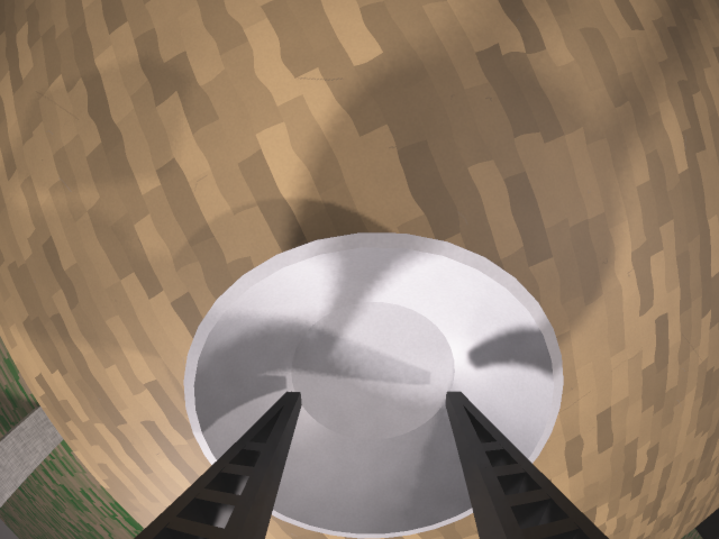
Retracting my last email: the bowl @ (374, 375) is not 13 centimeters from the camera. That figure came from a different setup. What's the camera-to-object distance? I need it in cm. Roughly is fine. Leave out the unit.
11
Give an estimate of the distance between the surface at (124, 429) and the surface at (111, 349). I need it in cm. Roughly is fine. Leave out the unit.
4
